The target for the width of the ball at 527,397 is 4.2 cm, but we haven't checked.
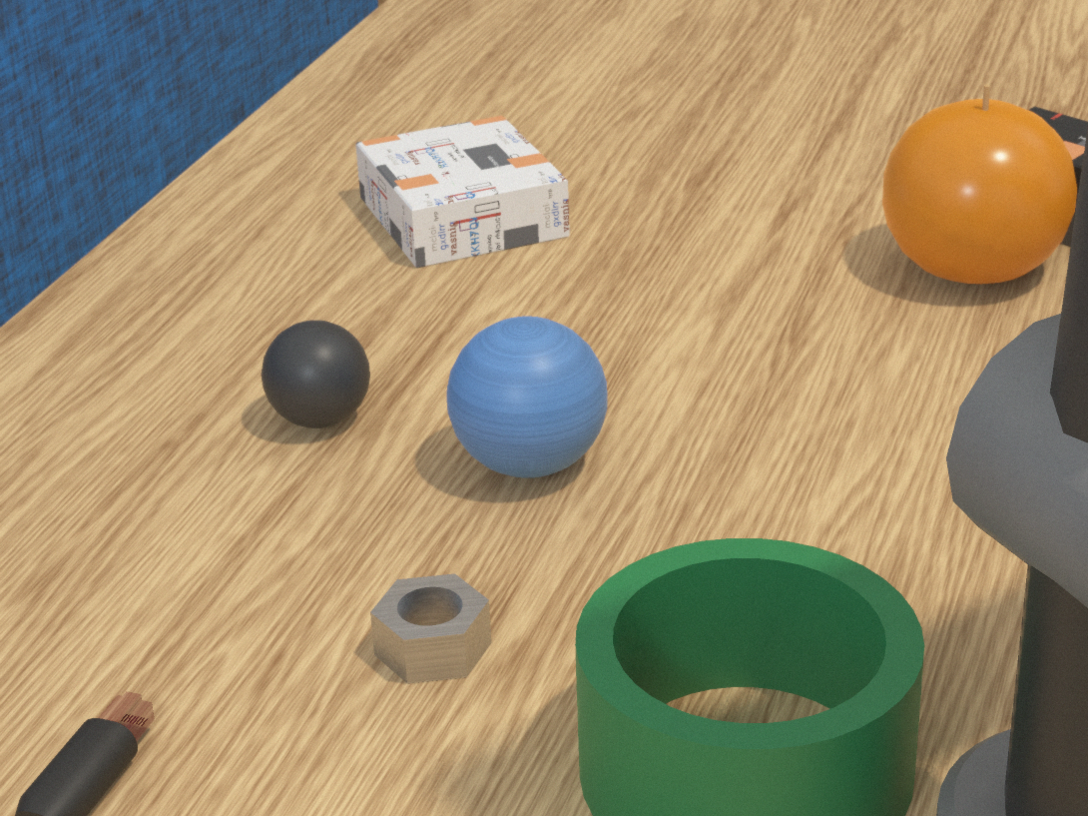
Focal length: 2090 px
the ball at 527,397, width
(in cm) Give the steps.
Distance from the camera ≈ 72.3 cm
Endpoints: (455, 433), (598, 361)
Size in the image = √((598 - 455)² + (433 - 361)²) = 160 px
Actual size = distance from the camera × size in the image / focal length = 72.3 × 160 / 2090 = 5.5 cm
